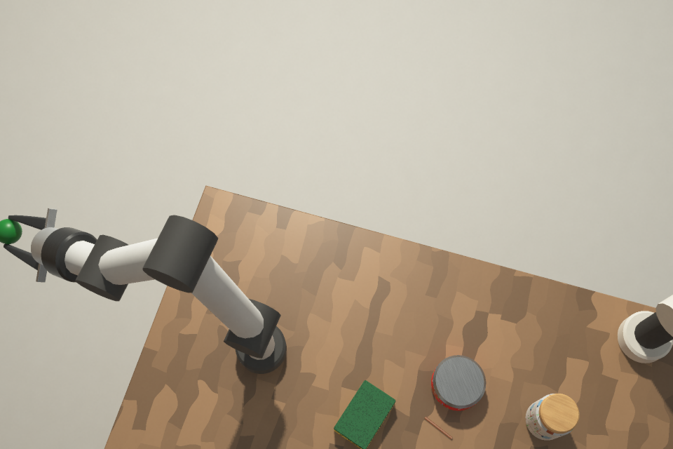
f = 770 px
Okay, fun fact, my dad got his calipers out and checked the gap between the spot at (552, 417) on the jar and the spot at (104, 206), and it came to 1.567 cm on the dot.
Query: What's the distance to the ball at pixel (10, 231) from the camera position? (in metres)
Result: Approximately 1.175 meters.
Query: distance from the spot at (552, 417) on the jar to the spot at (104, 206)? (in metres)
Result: That 1.567 cm doesn't fit this picture. I'd estimate 1.567 meters.
